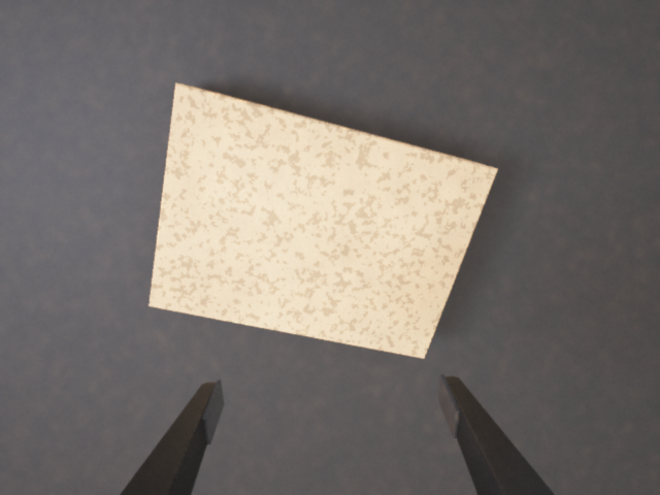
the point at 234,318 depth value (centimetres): 19.5
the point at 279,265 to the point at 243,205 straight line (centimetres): 3.3
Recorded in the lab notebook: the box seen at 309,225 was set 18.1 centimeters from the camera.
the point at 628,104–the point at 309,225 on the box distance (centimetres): 17.1
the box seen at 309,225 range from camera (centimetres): 18.1
